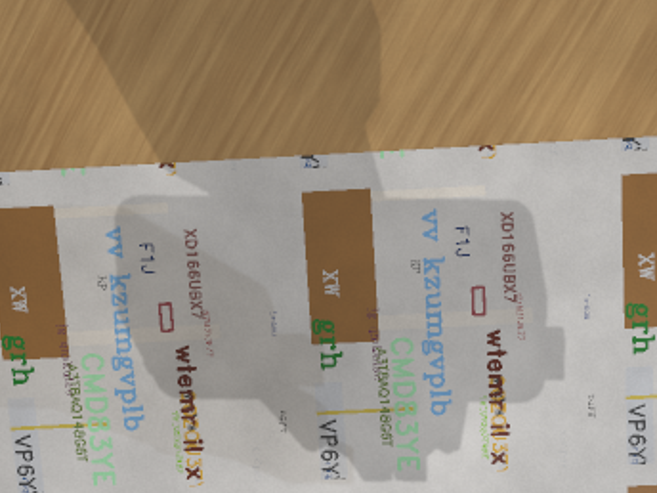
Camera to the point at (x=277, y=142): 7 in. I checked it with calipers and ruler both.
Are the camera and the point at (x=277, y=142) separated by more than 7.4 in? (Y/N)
N
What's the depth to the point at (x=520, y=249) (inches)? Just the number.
6.4
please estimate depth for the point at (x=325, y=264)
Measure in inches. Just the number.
6.8
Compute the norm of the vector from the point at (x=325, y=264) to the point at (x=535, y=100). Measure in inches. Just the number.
3.2
